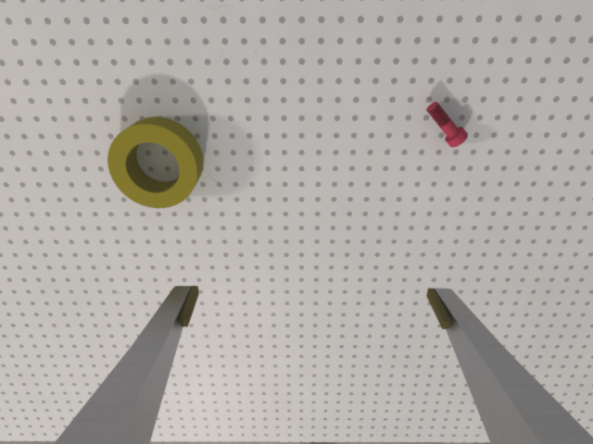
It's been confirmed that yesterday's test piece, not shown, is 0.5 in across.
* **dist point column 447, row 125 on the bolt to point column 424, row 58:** 1.6 in
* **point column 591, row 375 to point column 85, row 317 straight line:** 16.4 in
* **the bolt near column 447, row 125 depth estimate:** 9.7 in
